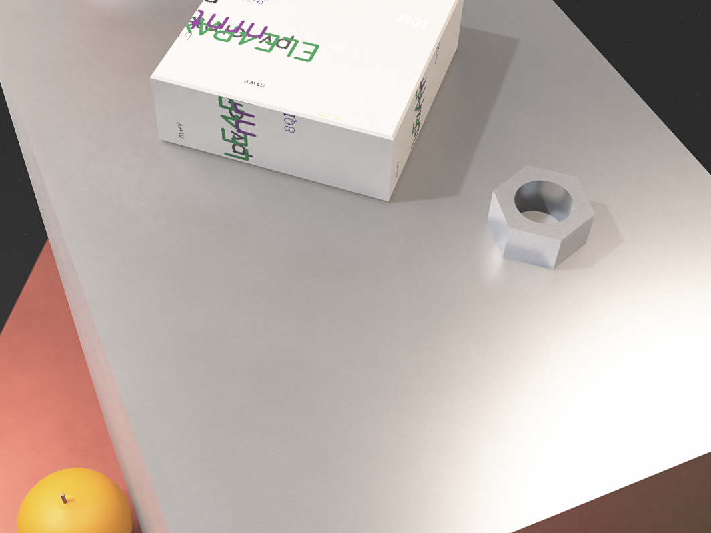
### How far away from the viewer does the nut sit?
It's about 317 millimetres away.

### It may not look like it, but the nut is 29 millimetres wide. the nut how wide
I'll go with the given 29 millimetres.

